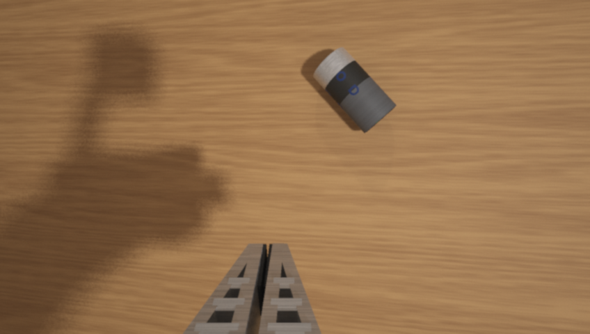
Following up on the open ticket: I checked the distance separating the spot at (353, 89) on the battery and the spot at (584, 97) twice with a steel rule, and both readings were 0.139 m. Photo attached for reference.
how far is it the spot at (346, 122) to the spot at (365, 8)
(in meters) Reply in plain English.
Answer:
Straight line: 0.075 m.
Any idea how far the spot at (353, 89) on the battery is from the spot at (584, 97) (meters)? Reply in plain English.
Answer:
0.139 m
